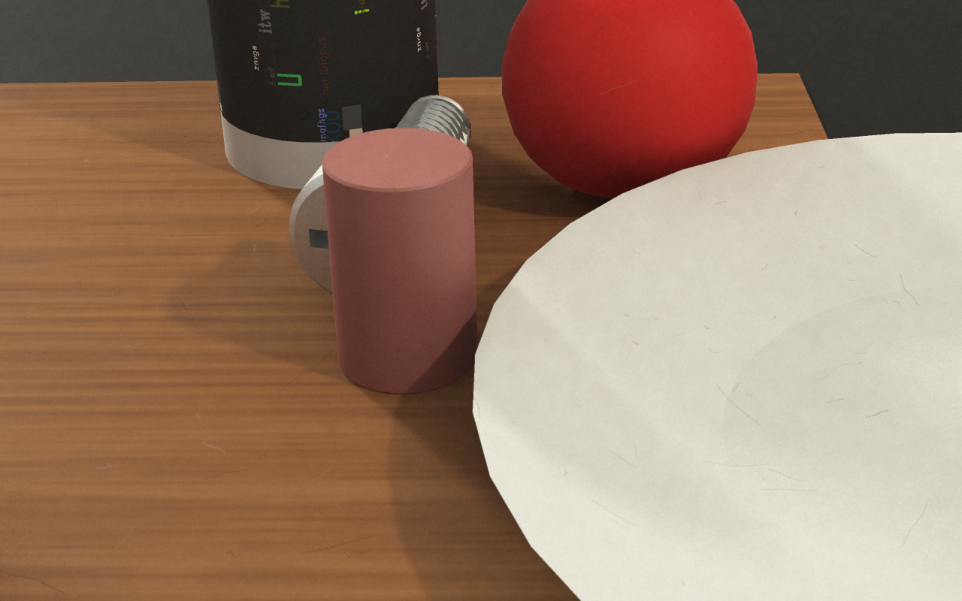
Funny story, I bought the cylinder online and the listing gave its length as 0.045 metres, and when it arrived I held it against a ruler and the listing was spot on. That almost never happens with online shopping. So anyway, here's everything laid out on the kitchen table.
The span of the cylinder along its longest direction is 0.045 metres.
